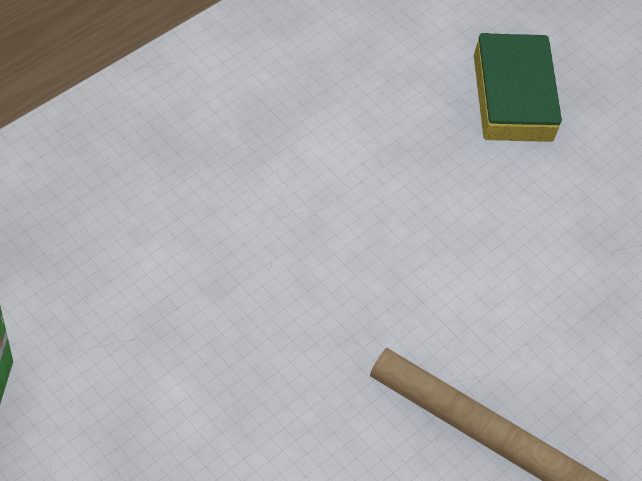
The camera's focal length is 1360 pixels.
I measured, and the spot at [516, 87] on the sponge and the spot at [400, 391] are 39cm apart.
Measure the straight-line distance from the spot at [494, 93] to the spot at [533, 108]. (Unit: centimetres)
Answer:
about 4.5 cm
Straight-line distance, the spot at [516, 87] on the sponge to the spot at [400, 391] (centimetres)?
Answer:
39 cm
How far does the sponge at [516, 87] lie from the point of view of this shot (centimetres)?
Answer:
about 149.6 cm
